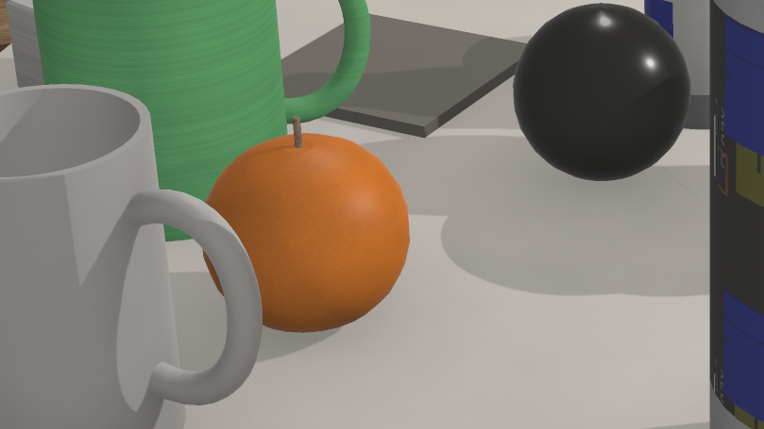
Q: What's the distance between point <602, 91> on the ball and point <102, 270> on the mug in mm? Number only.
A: 219
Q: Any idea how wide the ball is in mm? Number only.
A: 65
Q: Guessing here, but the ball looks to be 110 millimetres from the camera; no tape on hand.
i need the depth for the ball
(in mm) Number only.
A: 743
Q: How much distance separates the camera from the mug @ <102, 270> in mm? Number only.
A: 582
